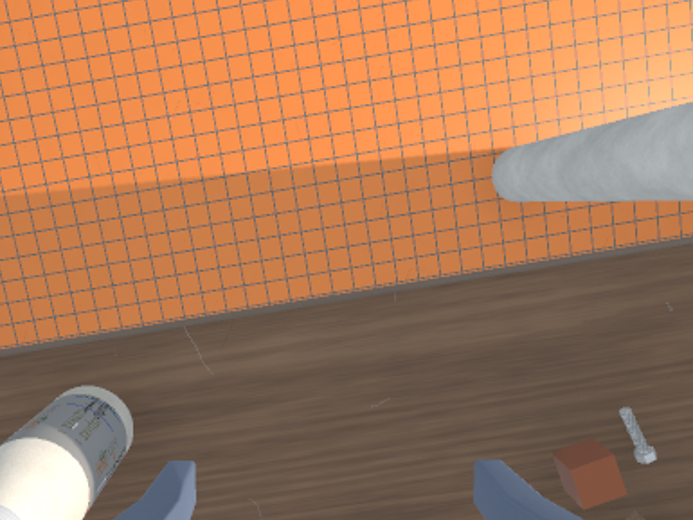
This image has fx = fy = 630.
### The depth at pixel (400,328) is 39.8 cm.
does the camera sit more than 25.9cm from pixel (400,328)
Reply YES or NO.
YES.

